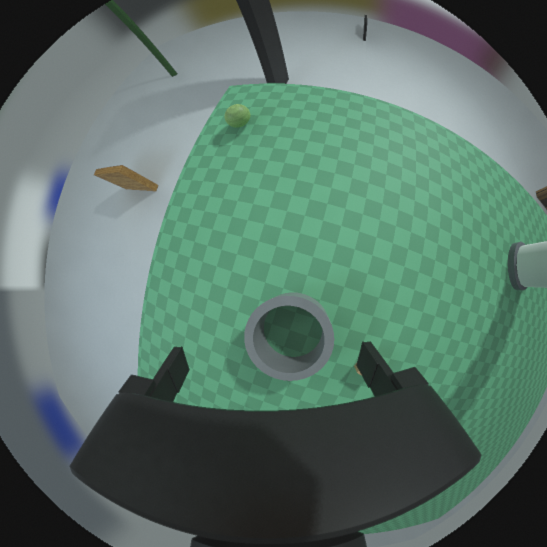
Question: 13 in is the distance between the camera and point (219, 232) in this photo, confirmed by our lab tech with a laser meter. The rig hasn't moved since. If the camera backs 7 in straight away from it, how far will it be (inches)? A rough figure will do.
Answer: 20

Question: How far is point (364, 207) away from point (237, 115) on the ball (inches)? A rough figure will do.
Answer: 11

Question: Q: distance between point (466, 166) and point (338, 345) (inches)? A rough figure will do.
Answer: 19

